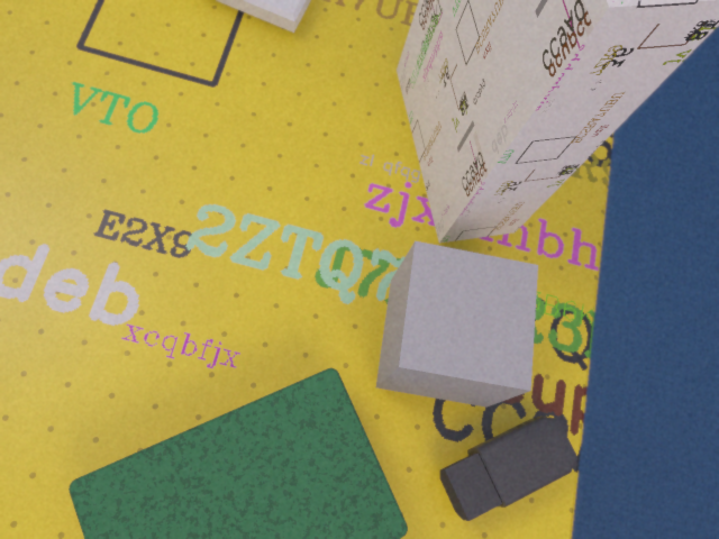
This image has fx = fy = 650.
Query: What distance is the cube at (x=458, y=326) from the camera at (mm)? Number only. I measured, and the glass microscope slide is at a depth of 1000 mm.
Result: 238
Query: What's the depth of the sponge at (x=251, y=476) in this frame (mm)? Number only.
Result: 233
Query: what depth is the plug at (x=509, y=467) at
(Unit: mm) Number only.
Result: 257
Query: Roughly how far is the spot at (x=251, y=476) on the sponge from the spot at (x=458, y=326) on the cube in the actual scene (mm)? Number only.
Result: 93
